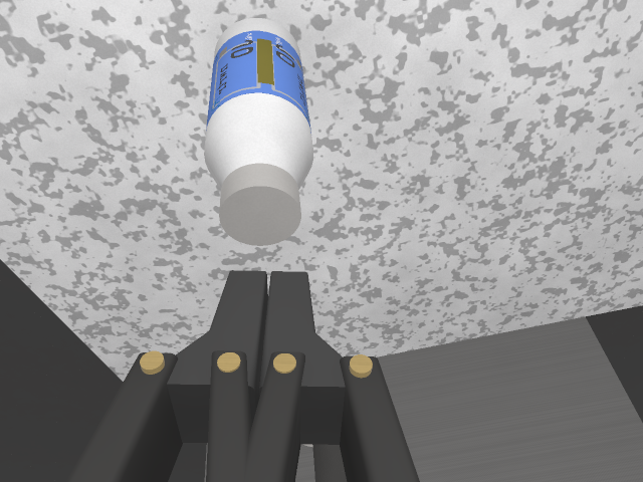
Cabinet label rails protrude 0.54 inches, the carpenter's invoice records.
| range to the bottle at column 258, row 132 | 7.8 inches |
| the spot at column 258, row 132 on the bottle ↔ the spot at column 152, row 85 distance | 4.5 inches |
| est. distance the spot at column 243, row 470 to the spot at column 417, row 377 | 25 inches |
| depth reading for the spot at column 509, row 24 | 10.9 inches |
